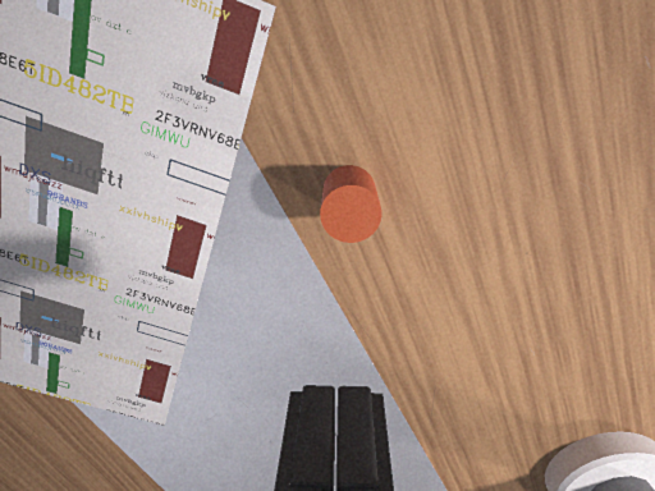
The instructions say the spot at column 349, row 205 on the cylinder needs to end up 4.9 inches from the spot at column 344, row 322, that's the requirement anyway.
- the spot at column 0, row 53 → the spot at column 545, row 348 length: 14 inches
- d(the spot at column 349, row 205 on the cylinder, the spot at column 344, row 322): 4 inches
